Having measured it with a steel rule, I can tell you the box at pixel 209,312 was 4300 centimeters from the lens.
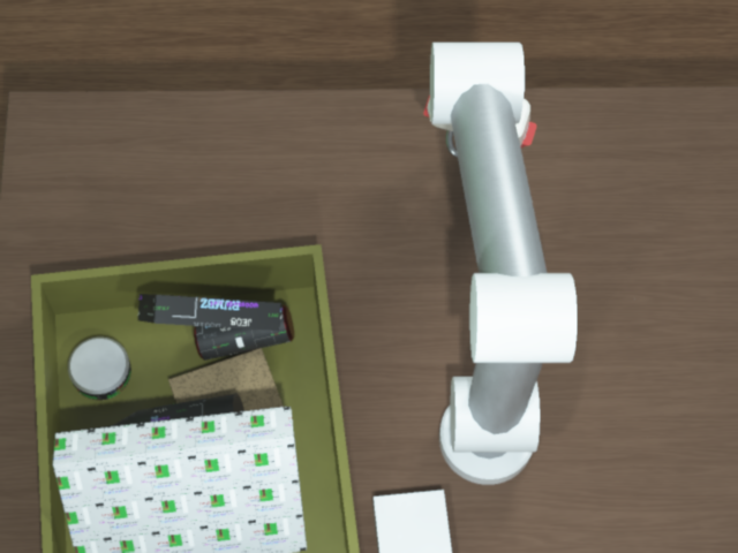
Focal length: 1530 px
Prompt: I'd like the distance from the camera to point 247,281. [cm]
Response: about 217 centimeters

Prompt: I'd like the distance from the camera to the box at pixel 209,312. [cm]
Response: It looks closer to 199 centimeters, so I'd double-check that 4300 centimeters.

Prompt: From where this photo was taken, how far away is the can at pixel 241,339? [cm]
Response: about 211 centimeters

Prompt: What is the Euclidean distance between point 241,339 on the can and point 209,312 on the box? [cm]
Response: about 14 centimeters

